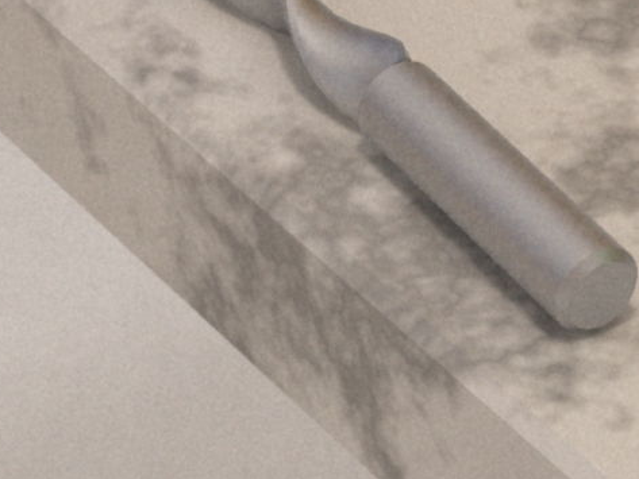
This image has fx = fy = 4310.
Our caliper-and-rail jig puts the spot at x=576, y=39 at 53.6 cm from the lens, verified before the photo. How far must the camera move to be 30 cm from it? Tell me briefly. Going by the figure you gave, it's 23.6 cm.
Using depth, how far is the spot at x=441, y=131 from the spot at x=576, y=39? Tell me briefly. 4 cm
